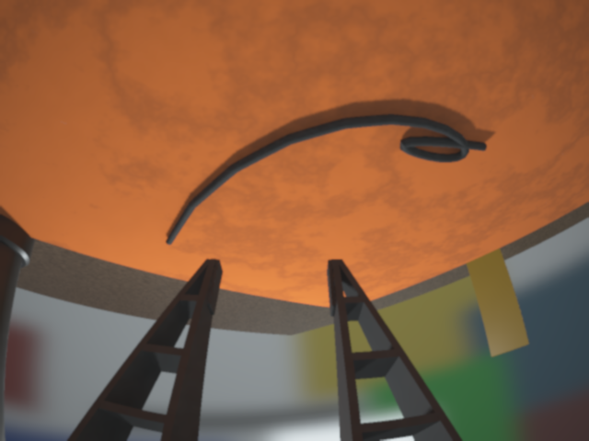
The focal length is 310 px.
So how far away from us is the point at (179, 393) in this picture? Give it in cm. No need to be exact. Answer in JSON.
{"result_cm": 8}
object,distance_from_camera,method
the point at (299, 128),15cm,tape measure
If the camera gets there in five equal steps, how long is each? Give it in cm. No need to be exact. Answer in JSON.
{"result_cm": 3}
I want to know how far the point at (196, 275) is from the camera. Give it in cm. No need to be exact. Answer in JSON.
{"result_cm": 12}
